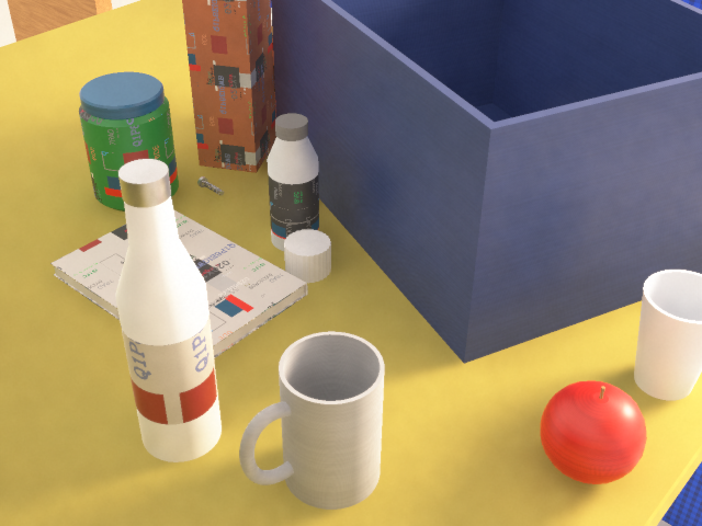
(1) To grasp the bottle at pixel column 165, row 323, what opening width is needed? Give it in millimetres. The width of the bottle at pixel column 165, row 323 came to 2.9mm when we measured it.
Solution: About 58mm, going by the photo. Is 2.9mm a typo?
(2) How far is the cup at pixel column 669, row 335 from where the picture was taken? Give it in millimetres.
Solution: 672mm
